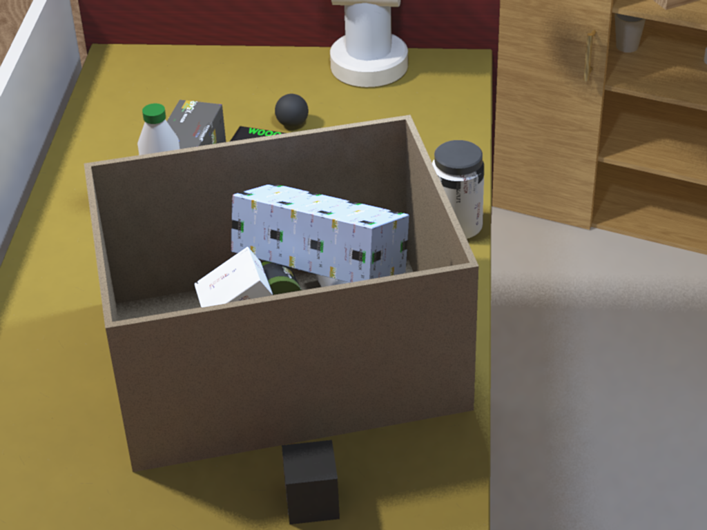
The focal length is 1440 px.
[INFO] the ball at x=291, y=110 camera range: 2.11 m
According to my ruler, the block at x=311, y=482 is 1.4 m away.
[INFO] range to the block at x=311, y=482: 1.4 m
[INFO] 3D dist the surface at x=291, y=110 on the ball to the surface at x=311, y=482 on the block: 0.69 m
